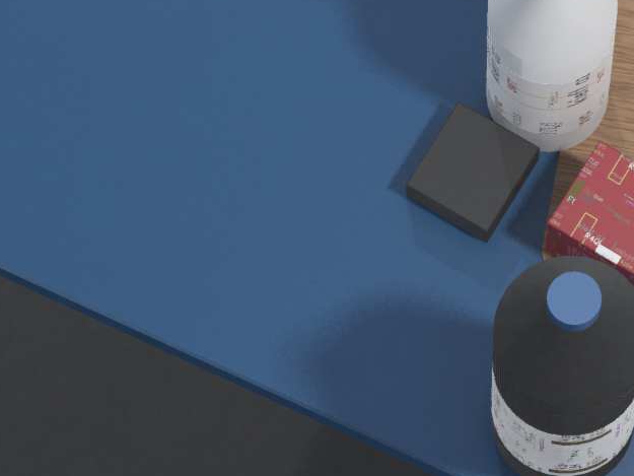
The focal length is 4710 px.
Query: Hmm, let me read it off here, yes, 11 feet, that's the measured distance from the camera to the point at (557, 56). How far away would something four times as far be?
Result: 44 feet
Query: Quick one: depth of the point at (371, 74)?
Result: ~11.8 feet
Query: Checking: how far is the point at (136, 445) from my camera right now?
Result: ~14.5 feet
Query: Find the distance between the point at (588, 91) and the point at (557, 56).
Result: ~0.4 feet
